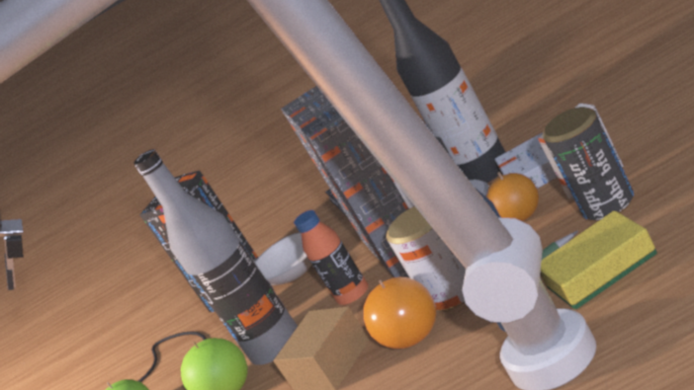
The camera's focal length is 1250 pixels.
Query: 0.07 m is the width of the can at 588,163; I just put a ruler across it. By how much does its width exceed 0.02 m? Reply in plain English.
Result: It works out to 0.05 m.
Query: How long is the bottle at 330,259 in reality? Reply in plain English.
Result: 0.14 m.
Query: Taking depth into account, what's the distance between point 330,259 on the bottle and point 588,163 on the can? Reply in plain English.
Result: I get 0.38 m.
